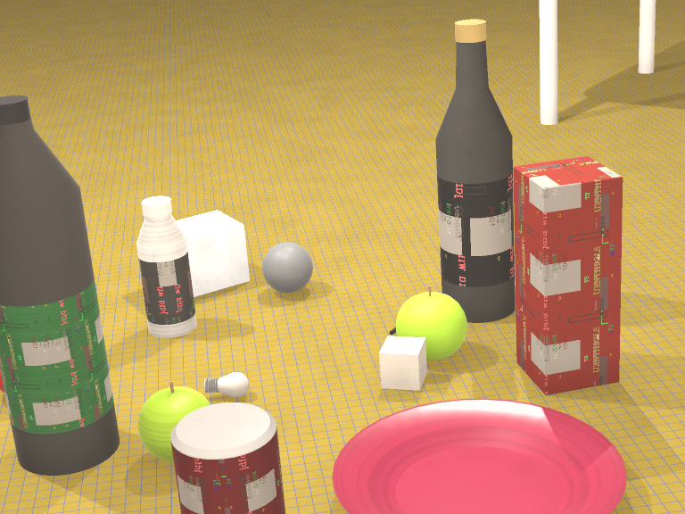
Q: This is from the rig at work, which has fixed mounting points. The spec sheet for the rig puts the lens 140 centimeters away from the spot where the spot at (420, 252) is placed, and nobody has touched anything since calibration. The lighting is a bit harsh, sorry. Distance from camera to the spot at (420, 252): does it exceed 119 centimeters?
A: yes
